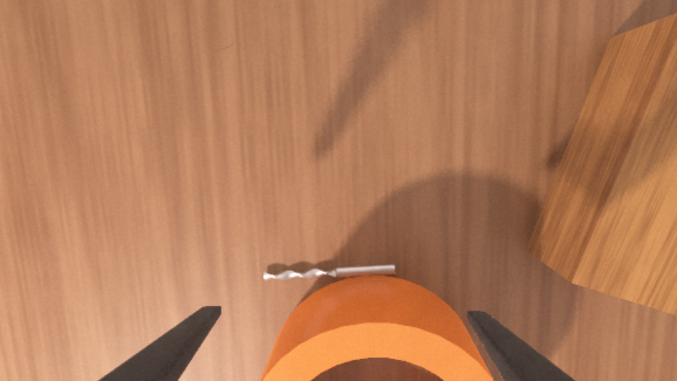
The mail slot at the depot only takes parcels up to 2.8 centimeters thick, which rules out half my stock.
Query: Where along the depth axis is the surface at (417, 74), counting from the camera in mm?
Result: 177 mm
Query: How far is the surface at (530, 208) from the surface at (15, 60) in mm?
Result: 245 mm
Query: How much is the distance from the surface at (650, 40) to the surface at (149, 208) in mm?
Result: 219 mm
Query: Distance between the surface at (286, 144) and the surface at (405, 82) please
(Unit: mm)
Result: 61 mm
